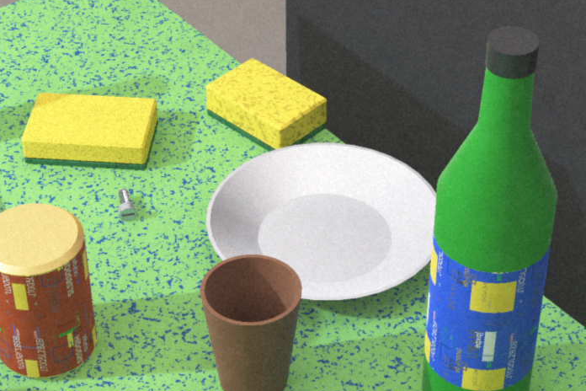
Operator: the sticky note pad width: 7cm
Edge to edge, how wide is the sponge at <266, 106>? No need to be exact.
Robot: ~7cm
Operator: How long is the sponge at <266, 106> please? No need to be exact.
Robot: ~10cm
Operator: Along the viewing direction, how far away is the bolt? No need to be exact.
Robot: ~121cm
